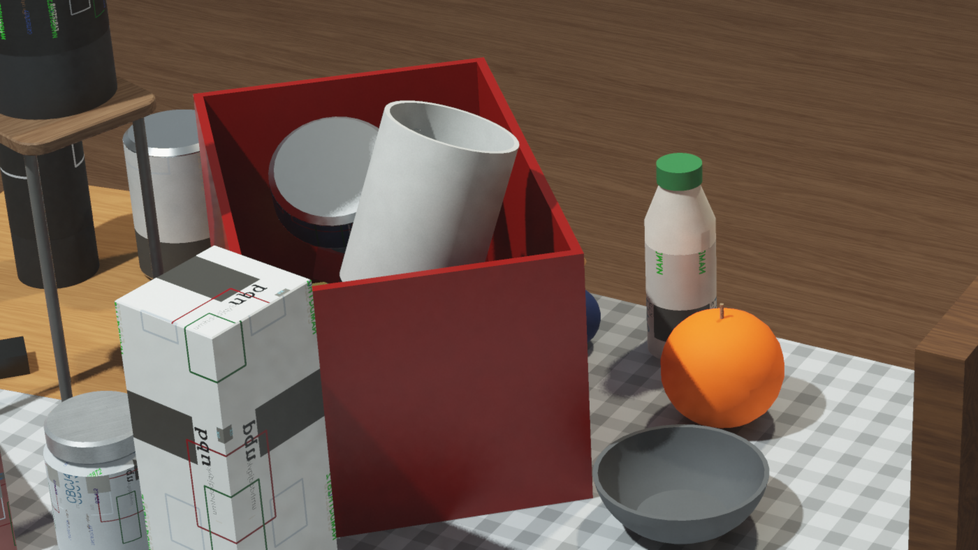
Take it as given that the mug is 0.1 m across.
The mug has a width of 0.1 m.
